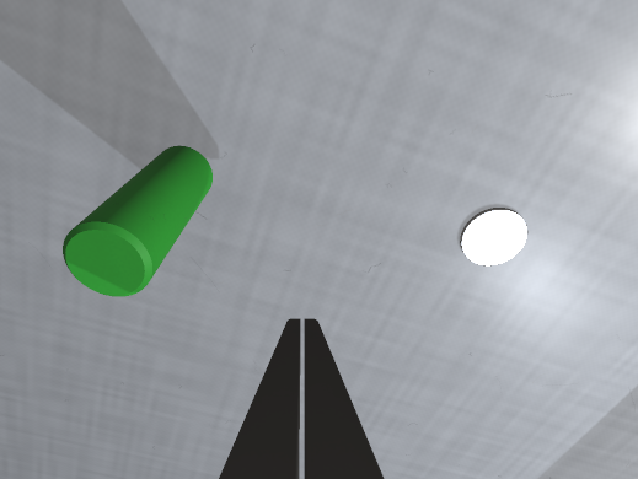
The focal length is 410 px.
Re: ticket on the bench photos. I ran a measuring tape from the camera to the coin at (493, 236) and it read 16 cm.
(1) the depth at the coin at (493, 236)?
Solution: 16 cm
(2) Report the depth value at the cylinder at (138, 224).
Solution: ~9.7 cm
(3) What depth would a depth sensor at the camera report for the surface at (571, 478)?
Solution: ~23.8 cm
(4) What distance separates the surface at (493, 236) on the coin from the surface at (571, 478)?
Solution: ~17.8 cm
